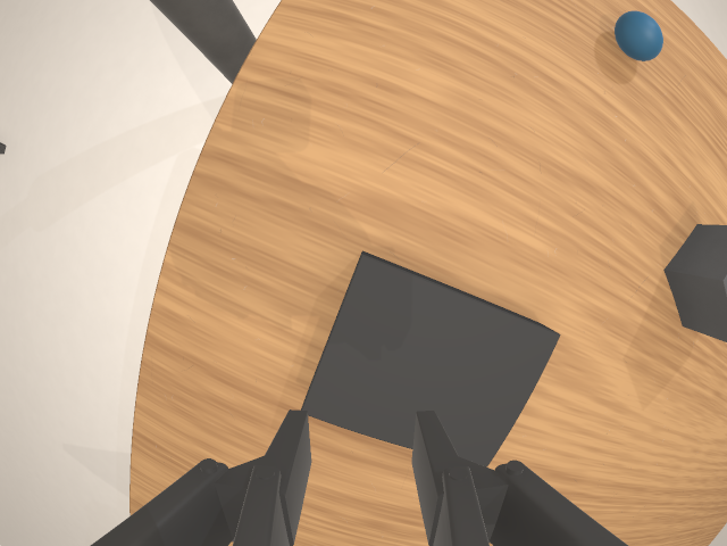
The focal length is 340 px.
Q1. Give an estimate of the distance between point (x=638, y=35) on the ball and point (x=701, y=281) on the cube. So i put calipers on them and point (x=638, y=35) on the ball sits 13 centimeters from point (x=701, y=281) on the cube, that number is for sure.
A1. 13 centimeters

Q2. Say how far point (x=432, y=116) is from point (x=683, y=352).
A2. About 21.3 centimeters

